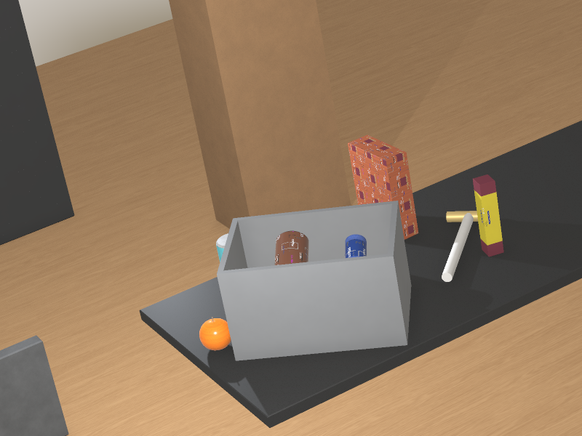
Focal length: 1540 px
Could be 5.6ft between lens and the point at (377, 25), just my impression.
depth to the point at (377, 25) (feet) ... 24.5
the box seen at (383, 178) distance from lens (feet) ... 12.1
